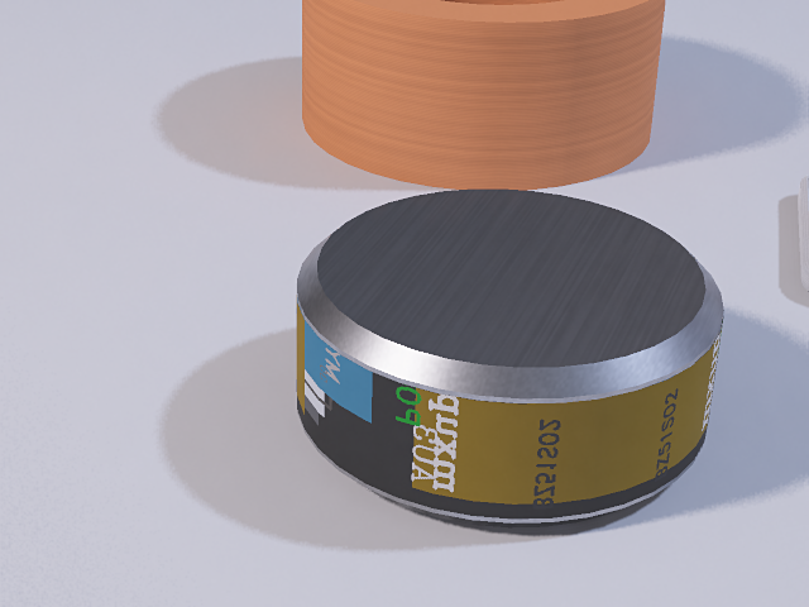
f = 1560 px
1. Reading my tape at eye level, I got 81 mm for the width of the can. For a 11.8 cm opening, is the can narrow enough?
yes
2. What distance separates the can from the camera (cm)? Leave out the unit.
28
